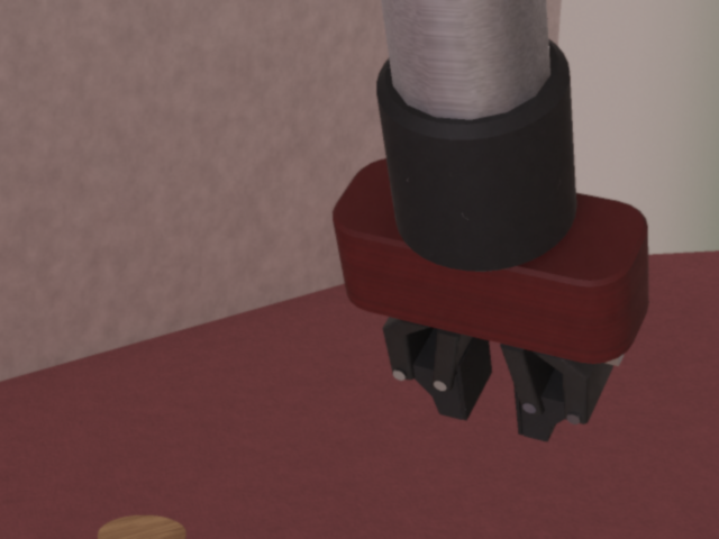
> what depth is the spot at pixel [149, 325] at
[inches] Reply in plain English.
Its depth is about 179.8 inches.
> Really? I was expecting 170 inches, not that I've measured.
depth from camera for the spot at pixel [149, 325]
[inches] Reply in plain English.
179.8 inches from the camera.
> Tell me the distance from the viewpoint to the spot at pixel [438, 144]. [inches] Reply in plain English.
The camera is 17.7 inches from the spot at pixel [438, 144].
